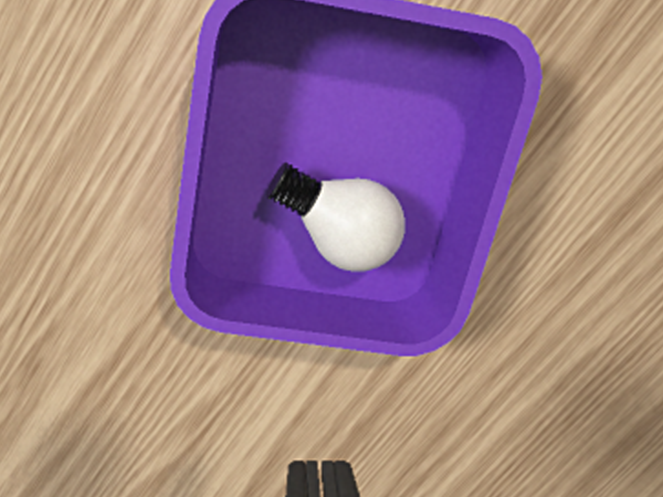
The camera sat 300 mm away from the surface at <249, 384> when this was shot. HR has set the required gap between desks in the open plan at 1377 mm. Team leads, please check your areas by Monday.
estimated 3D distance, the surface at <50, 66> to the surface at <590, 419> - 314 mm.
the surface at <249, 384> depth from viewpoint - 300 mm.
